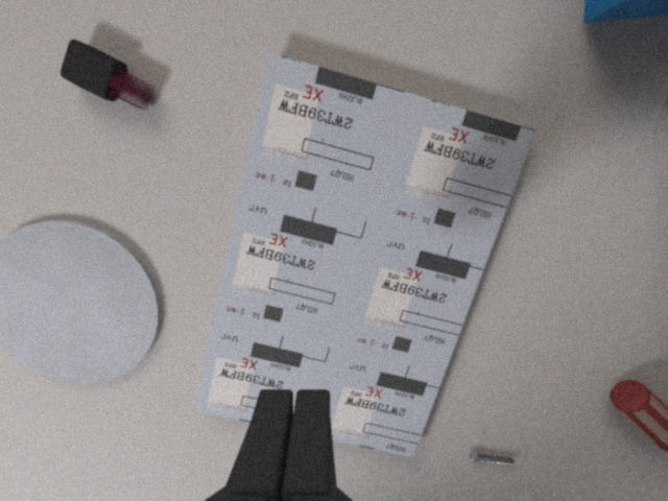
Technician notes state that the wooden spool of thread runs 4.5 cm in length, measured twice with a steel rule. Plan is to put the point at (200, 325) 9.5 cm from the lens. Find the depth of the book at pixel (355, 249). 18.3 cm.
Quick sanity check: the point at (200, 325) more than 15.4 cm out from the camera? Yes.
